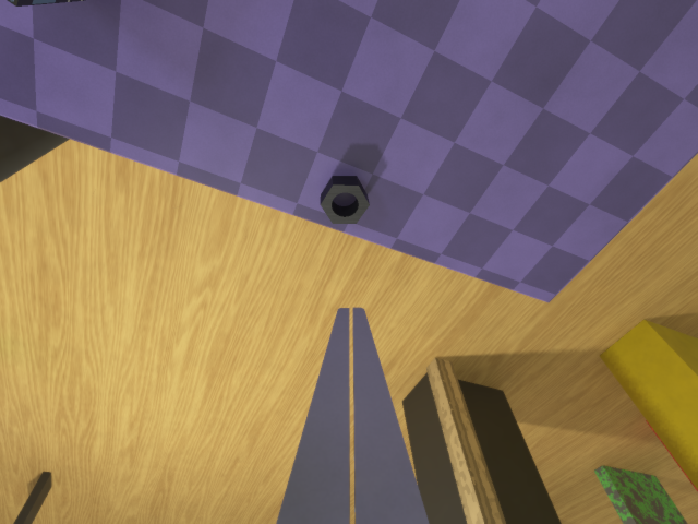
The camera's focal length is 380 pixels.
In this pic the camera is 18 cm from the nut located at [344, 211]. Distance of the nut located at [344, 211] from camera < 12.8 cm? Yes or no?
No
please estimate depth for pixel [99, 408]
115.6 cm
